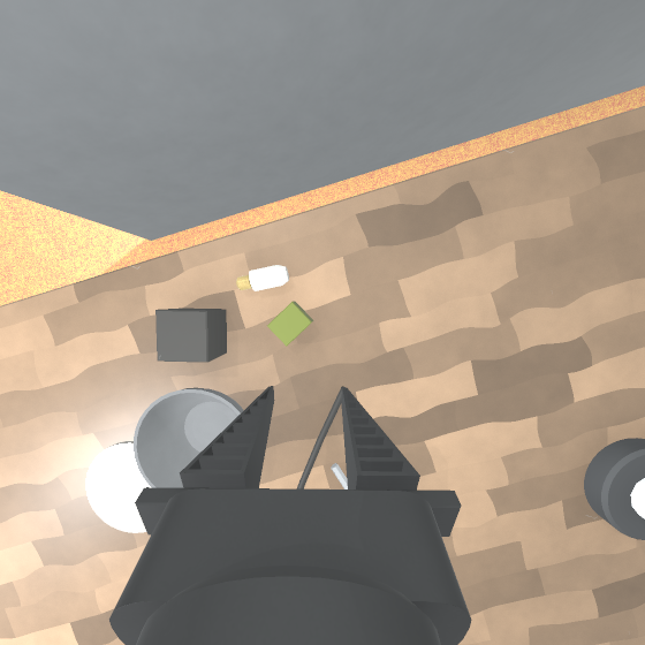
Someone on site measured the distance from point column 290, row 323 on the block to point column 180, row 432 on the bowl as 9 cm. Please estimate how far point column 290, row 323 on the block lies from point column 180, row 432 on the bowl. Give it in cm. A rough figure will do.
9 cm
